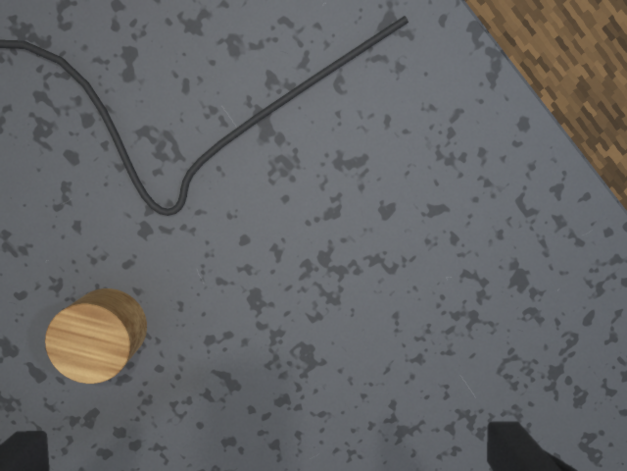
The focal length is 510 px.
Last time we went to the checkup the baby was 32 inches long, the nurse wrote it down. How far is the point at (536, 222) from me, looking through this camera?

approximately 8.9 inches

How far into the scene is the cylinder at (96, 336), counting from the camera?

approximately 8.1 inches

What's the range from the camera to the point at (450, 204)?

approximately 8.8 inches

